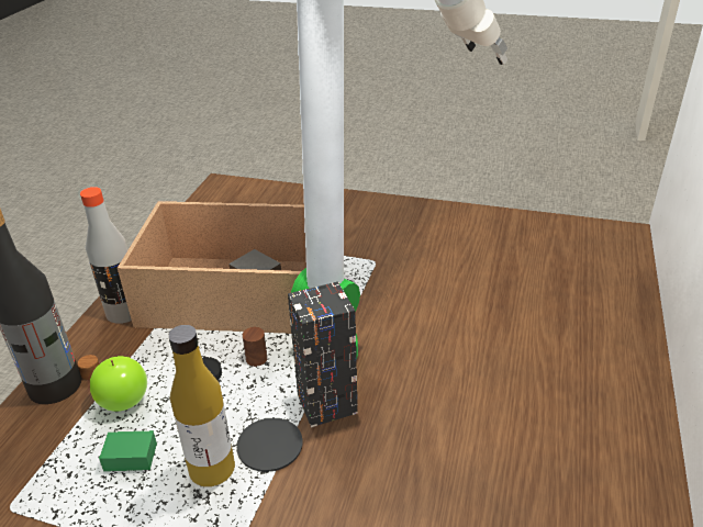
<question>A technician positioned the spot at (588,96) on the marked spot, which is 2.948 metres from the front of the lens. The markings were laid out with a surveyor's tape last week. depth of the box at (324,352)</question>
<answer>The camera is 0.69 metres from the box at (324,352).</answer>
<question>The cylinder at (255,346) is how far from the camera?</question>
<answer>0.805 metres.</answer>
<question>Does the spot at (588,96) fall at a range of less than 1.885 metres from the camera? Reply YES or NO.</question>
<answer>NO.</answer>
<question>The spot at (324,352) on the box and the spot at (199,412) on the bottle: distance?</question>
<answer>It comes to 0.137 metres.</answer>
